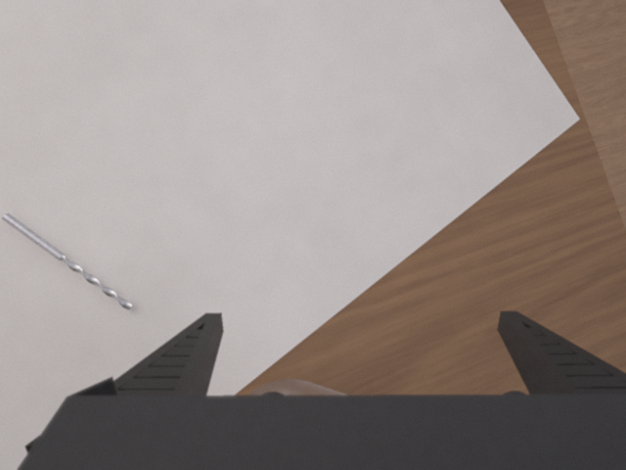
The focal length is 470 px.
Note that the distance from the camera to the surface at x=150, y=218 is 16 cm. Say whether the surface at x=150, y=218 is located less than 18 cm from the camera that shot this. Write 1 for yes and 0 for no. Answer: 1
